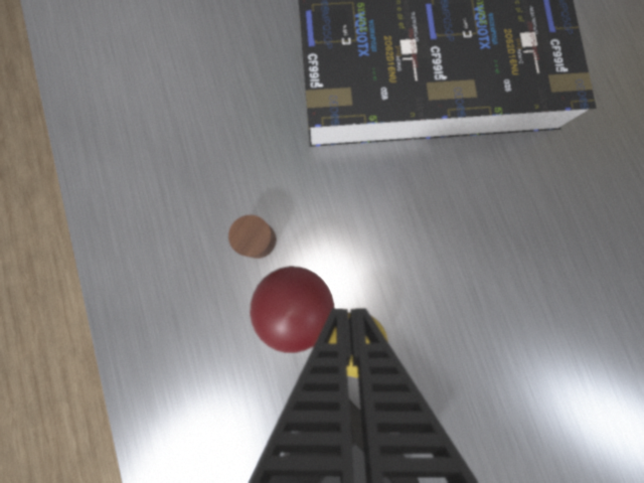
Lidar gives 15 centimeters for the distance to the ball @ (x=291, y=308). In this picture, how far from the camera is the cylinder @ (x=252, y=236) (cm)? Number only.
18.5
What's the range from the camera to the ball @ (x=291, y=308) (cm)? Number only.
15
